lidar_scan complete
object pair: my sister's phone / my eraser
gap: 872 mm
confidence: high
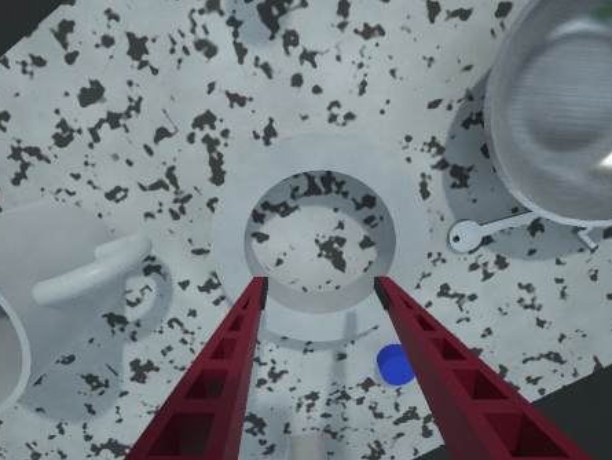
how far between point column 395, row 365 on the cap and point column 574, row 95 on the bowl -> 171 mm
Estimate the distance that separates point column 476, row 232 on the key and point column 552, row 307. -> 73 mm
